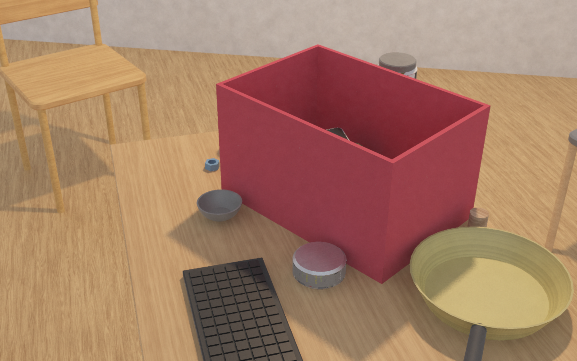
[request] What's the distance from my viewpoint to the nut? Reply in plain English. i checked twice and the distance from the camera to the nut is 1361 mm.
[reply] The nut has a depth from the camera of 1361 mm.
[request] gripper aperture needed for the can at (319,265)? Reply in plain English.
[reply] For the can at (319,265), the width is 79 mm.
